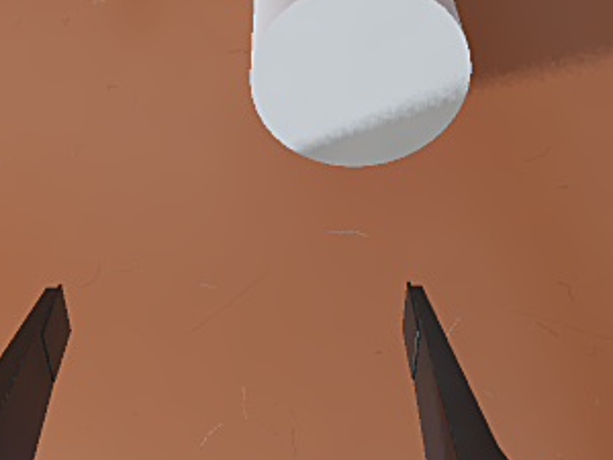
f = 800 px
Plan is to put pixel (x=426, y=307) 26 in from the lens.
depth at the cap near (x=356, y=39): 6 in
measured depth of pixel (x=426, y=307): 6 in
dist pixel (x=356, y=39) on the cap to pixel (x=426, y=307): 2 in
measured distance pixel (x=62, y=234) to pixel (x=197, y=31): 3 in
